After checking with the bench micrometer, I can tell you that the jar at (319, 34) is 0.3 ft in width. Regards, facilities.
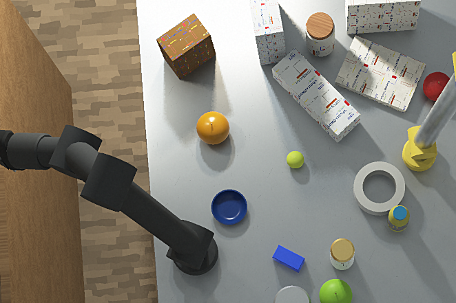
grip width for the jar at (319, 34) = 0.3 ft
